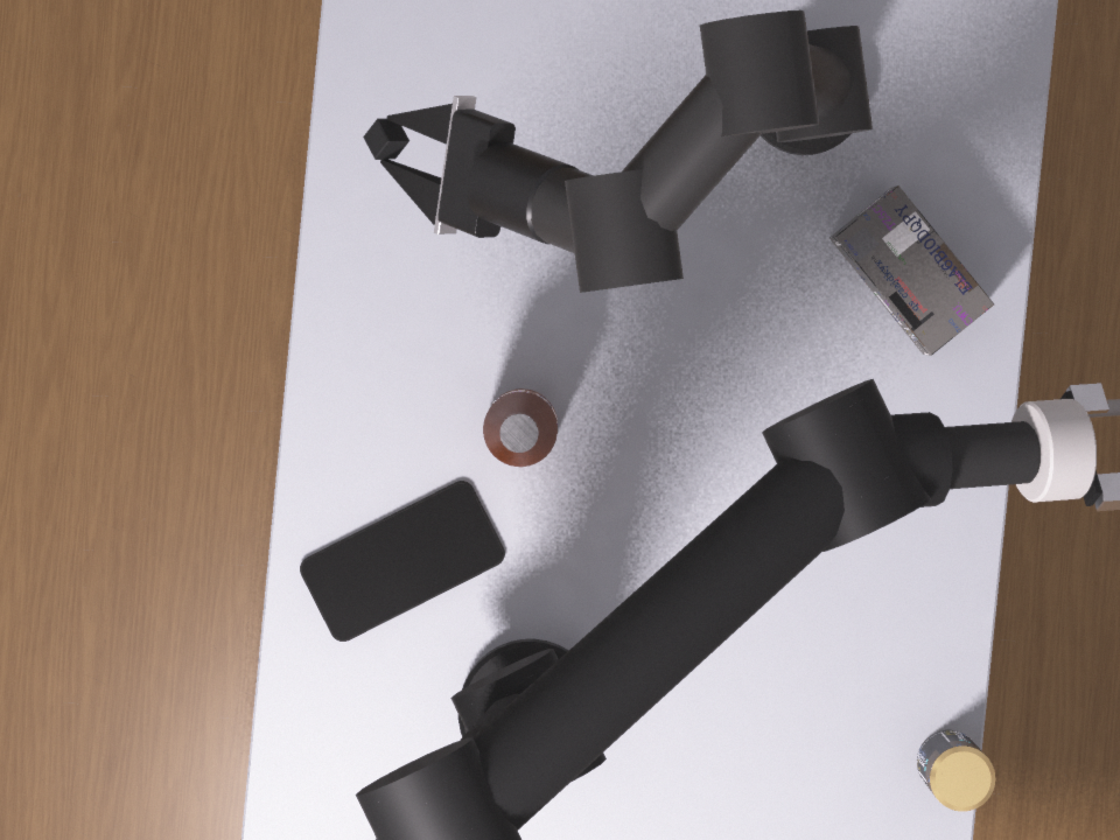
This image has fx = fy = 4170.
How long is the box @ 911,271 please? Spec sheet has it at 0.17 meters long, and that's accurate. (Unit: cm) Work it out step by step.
Physical span = 17.0 cm (given)
There's nothing to calculate: the length is 17.0 cm.
